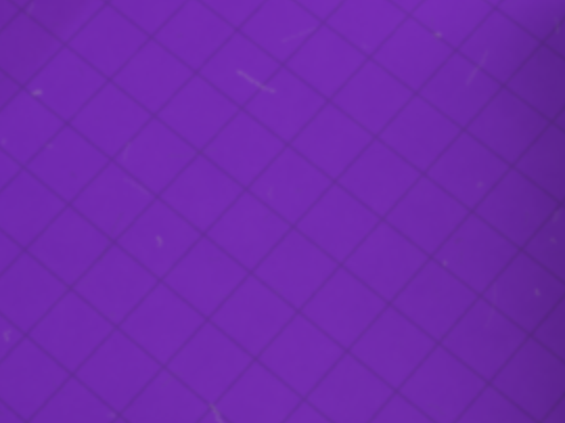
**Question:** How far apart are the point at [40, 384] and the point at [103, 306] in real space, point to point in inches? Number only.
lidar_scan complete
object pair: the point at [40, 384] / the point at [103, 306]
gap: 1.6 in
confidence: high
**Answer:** 1.6

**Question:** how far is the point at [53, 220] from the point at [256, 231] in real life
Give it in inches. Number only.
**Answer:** 3.4

